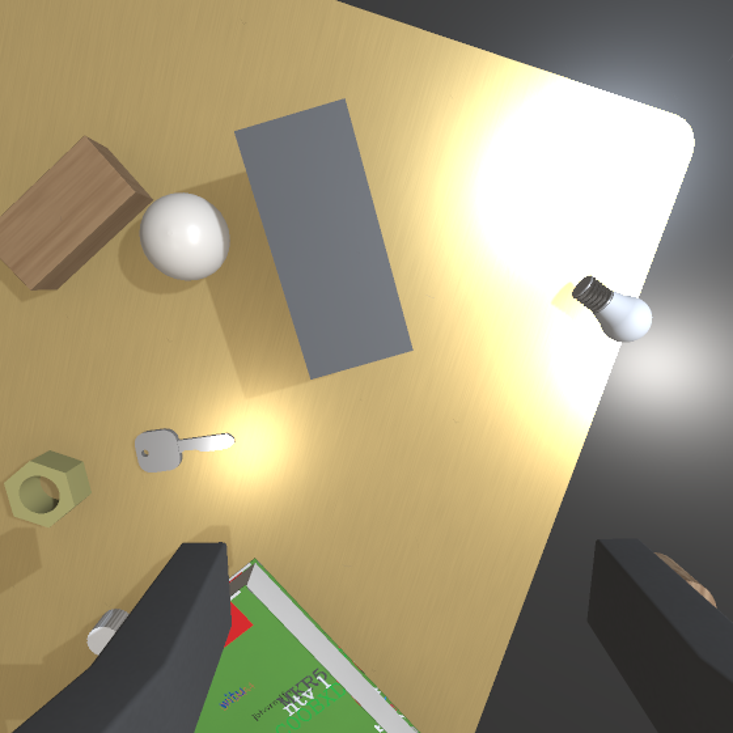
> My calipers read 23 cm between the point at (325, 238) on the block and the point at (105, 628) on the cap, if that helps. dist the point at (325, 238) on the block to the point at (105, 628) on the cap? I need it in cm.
23
